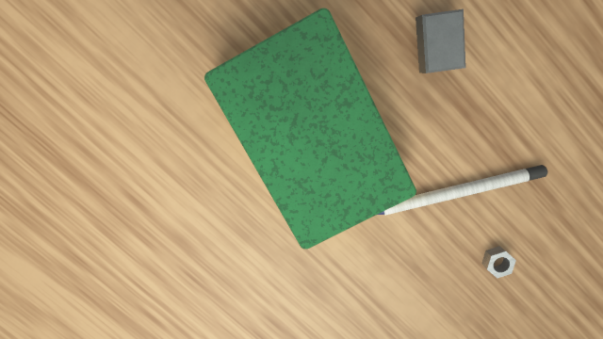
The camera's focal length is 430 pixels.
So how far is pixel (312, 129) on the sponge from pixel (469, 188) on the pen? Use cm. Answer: 10.6
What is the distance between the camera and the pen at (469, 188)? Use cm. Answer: 25.4
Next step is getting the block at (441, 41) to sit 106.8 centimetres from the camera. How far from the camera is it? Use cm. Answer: 22.6
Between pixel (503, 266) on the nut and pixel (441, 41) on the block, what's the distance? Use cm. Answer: 14.7
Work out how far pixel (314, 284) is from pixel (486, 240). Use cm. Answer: 11.3
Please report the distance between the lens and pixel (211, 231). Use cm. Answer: 26.6
